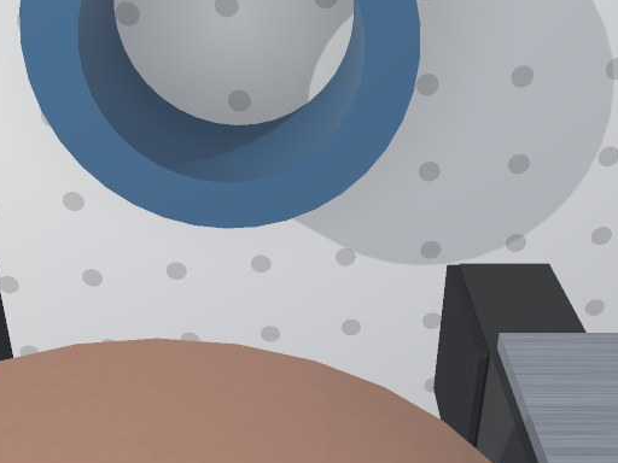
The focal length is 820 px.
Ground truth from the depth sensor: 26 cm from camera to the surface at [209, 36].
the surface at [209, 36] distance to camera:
26 cm
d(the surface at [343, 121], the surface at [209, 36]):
6.3 cm
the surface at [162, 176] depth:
23.1 cm
